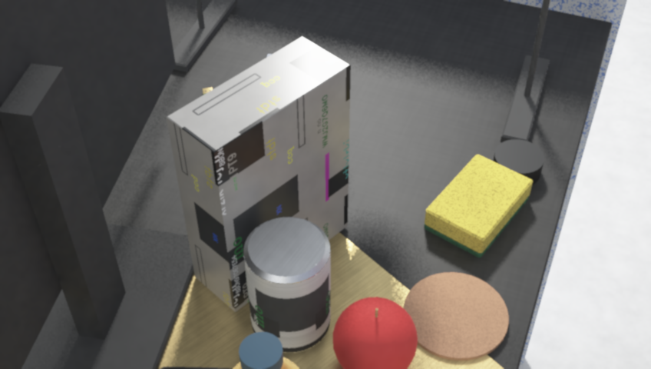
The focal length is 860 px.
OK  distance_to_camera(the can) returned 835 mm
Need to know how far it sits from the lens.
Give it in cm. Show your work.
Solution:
Depth = 83.5 cm (as stated)
Answer: 83.5 cm
